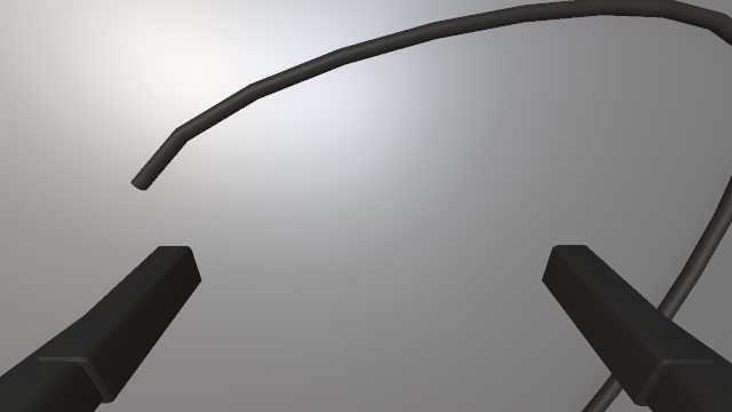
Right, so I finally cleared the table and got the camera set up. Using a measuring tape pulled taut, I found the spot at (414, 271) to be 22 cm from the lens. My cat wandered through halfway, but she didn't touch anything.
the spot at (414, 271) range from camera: 22 cm.
